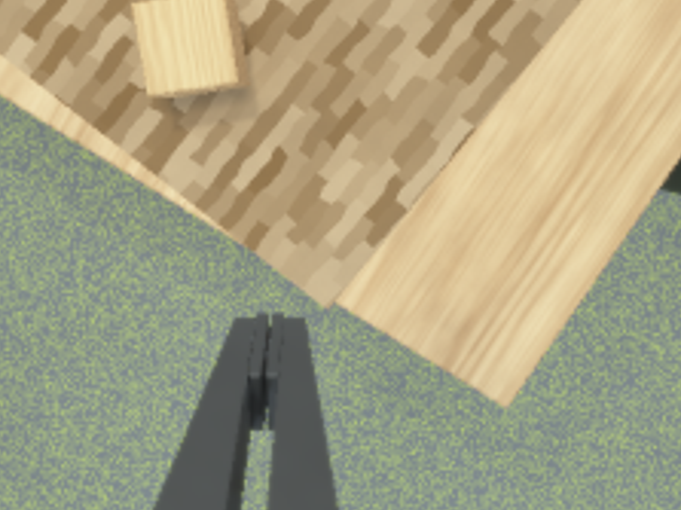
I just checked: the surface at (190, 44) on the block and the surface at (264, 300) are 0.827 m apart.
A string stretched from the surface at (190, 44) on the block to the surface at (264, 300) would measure 0.827 m.
